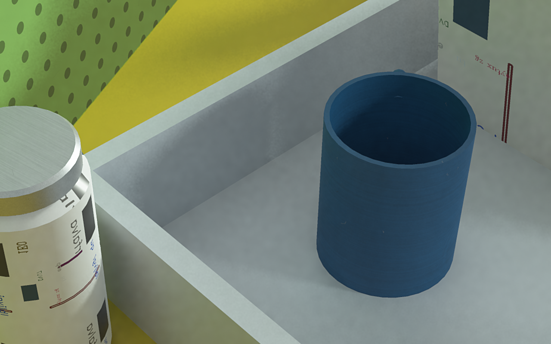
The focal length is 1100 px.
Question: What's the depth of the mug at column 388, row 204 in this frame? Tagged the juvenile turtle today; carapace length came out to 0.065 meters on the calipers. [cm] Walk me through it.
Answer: True size ≈ 7.8 cm
Edges: (320, 170), (464, 196)
Size in pixels = √((464 - 320)² + (196 - 170)²) = 146 px
Distance from the camera = focal length · true size / size in pixels = 1100 · 7.8 / 146 = 58.8 cm
